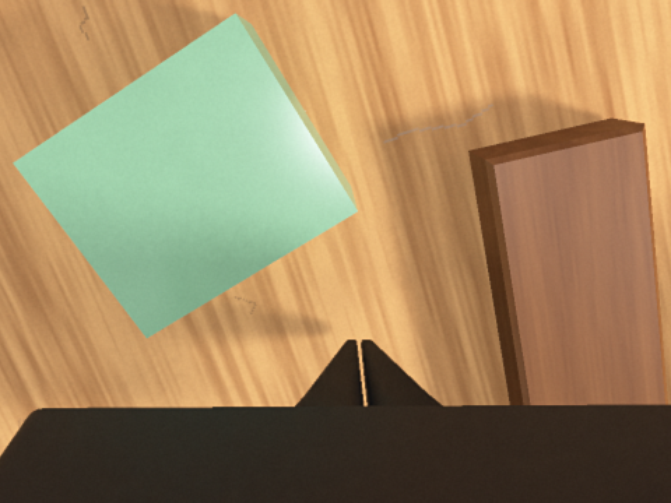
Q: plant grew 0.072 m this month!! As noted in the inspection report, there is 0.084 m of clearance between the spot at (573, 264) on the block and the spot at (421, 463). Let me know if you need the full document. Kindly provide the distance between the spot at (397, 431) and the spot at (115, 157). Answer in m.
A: 0.083 m.
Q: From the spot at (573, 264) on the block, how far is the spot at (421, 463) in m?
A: 0.084 m.
